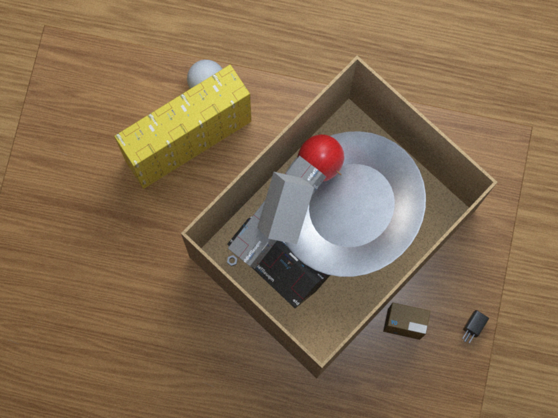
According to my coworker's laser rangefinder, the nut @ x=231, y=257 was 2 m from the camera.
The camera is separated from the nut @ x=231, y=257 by 2 m.
